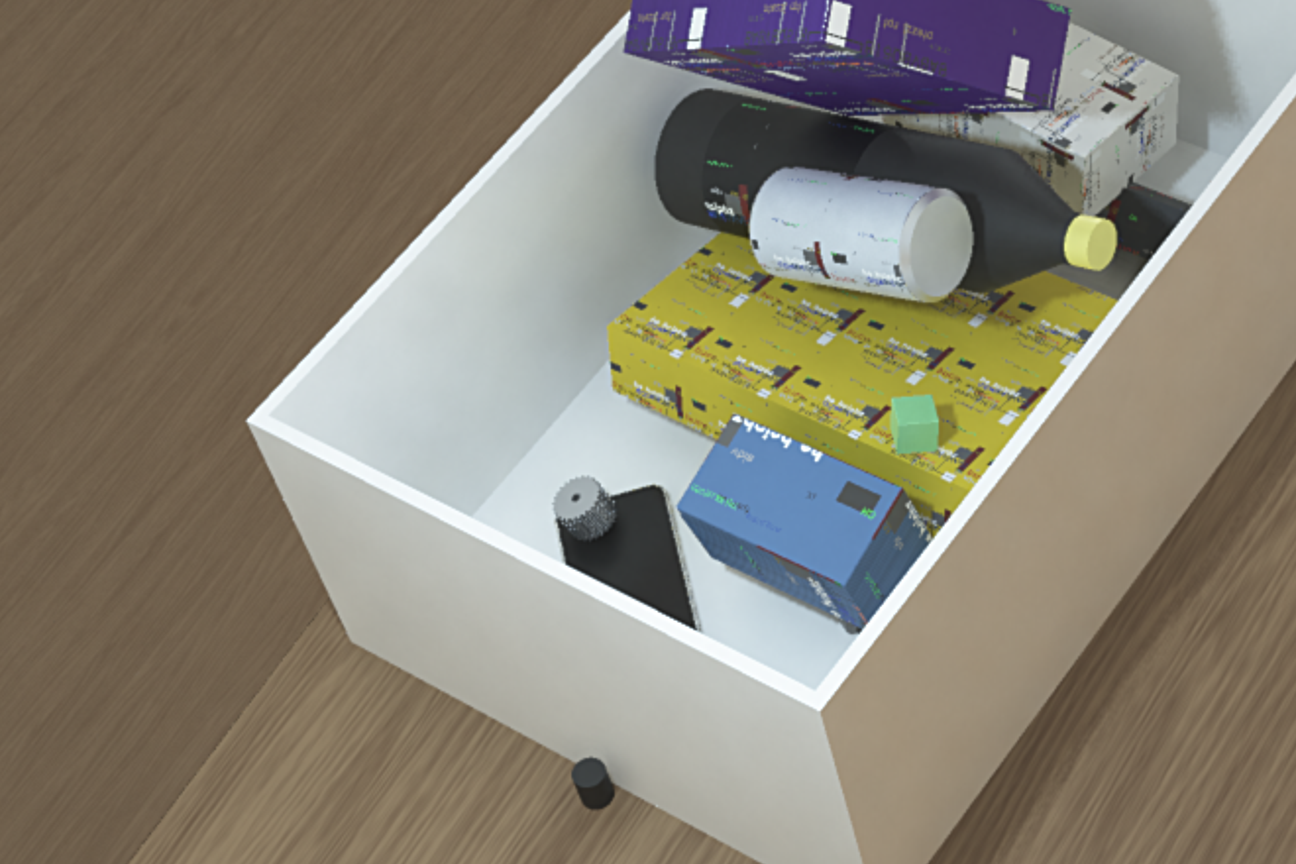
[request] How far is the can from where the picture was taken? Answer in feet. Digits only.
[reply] 5.9
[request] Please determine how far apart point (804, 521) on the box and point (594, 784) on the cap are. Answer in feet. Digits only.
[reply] 0.6
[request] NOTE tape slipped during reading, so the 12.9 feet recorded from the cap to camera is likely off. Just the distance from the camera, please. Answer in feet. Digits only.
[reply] 6
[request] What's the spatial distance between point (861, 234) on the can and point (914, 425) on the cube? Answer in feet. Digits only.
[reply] 0.4
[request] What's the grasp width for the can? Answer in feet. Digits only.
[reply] 0.2
